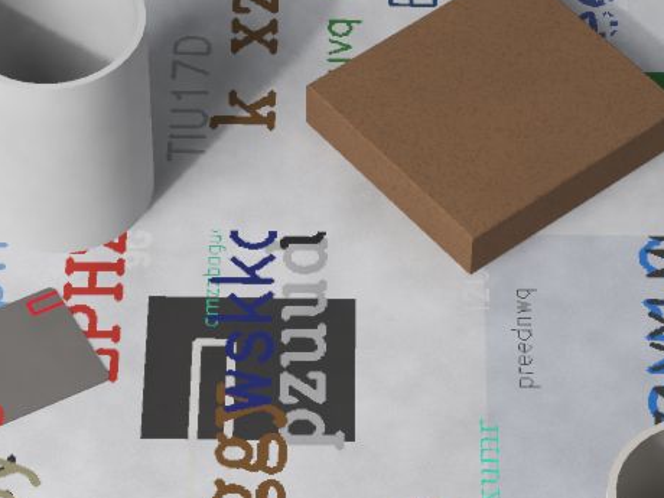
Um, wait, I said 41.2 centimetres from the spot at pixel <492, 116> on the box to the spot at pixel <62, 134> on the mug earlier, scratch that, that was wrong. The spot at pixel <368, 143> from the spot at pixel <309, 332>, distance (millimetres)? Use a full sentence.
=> As the crow flies, the spot at pixel <368, 143> to the spot at pixel <309, 332> is 88 mm.
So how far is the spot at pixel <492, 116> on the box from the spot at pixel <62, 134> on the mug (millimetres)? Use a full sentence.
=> In the real scene, the spot at pixel <492, 116> on the box and the spot at pixel <62, 134> on the mug are separated by 189 mm, point to point.
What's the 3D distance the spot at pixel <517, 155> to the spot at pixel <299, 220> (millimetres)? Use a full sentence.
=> The segment joining the spot at pixel <517, 155> and the spot at pixel <299, 220> has a length of 94 mm.
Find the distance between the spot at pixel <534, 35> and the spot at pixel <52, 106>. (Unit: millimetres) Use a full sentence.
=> Going straight from the spot at pixel <534, 35> to the spot at pixel <52, 106> covers 231 mm.
